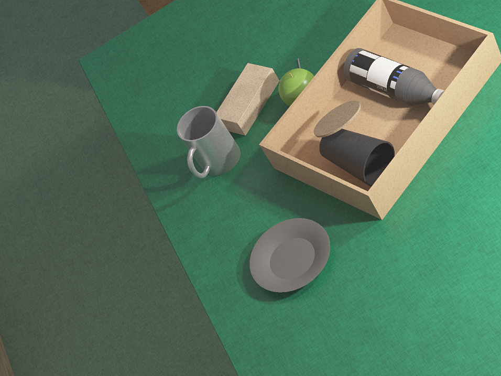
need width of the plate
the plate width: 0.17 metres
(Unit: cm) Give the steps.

True span = 17.0 cm (your figure)
So the width is 17.0 cm.
